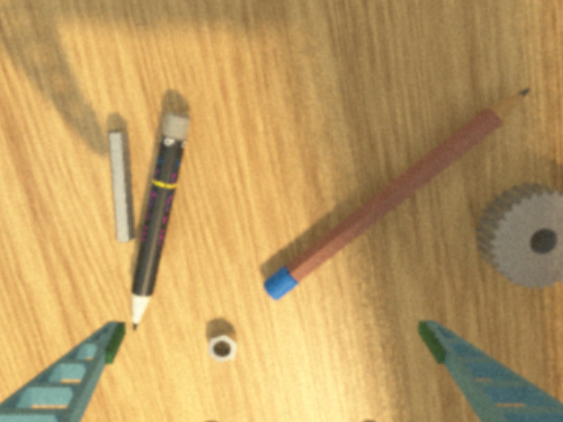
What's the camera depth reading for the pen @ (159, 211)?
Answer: It's 194 millimeters away.
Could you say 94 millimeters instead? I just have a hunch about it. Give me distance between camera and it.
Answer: The depth is 194 millimeters.
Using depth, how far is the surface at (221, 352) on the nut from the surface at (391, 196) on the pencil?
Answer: Somewhere around 109 millimeters.
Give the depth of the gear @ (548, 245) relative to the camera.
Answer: Roughly 210 millimeters.
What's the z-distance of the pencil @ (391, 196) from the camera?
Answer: The pencil @ (391, 196) sits about 200 millimeters away.
